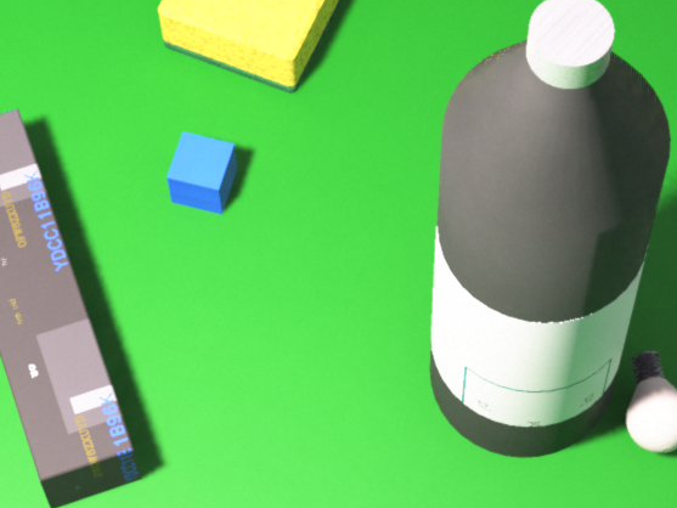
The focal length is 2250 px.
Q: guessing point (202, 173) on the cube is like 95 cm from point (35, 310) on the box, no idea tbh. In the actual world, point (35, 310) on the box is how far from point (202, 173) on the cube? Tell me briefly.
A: The distance is about 11 cm.
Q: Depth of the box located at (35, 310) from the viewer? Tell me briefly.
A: Somewhere near 105 cm.
